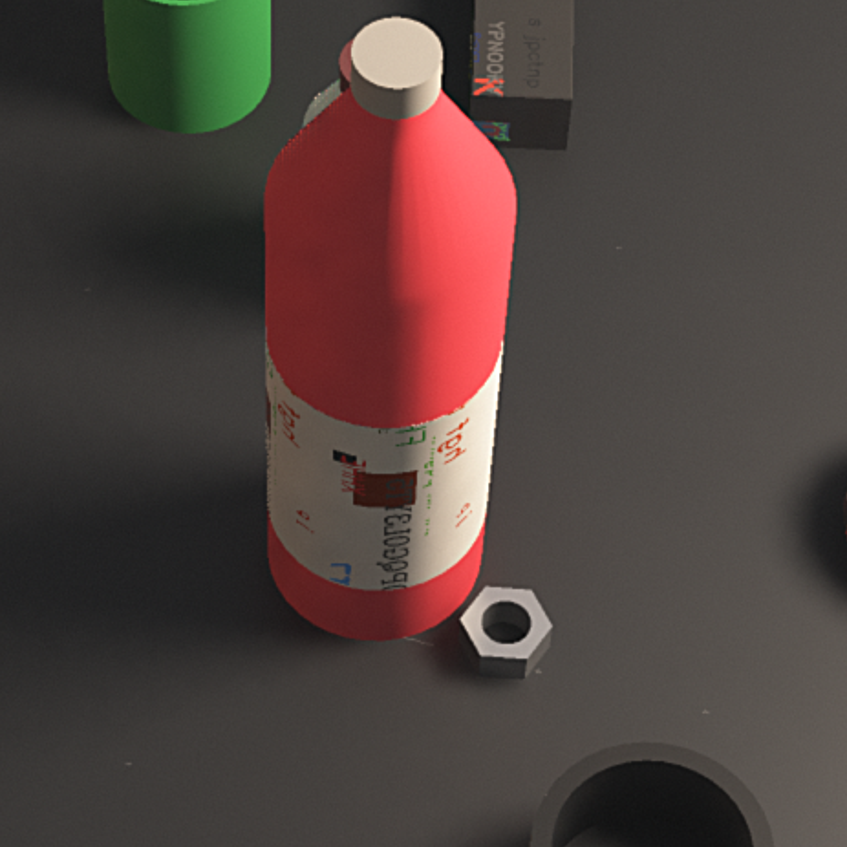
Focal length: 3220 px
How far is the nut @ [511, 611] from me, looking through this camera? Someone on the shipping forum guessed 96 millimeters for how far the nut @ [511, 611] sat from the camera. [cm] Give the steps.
True size ≈ 3.6 cm
Opposite edges: (460, 632), (549, 632)
Size in the image = 549 − 460 = 89 px
Distance from the camera = focal length × true size ÷ size in the image = 3220 × 3.6 ÷ 89 = 130.2 cm
